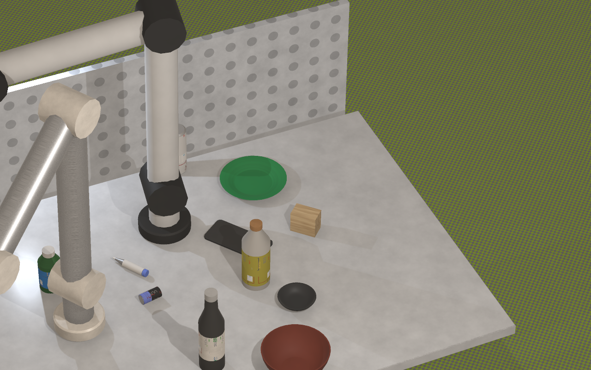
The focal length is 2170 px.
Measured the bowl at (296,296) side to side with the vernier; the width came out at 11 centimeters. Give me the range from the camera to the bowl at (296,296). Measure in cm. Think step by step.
Physical size = 11.0 cm (as stated)
Opposite edges: (277, 296), (316, 296)
Size in the image = 316 - 277 = 39 px
Depth = focal length * physical size / size in the image = 2170 * 11.0 / 39 = 612.1 cm
